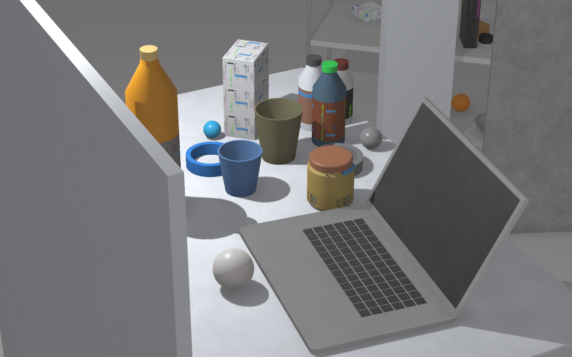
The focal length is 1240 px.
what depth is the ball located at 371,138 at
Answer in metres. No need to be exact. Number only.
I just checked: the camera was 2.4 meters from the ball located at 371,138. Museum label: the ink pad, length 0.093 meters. 2.4
